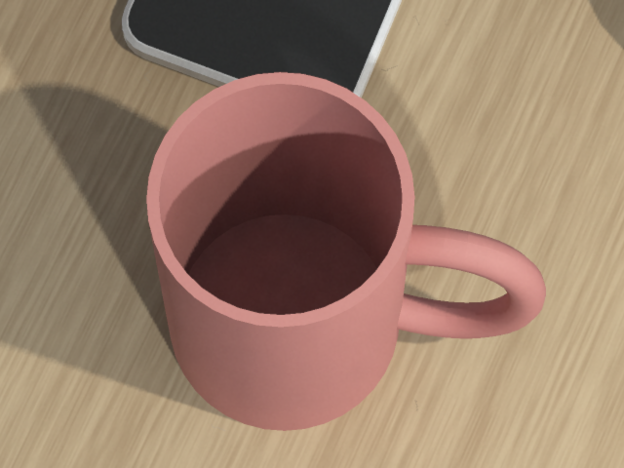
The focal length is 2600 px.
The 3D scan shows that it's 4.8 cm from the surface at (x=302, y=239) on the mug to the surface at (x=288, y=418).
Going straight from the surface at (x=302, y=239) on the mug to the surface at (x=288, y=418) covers 4.8 cm.
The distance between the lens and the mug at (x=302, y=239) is 63.7 cm.
